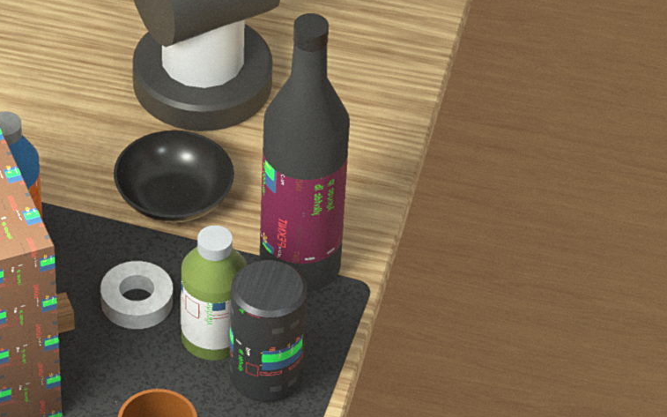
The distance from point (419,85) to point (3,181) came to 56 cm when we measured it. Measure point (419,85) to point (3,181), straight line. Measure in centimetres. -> 56 cm
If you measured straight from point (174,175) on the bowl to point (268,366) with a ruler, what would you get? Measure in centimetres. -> 29 cm
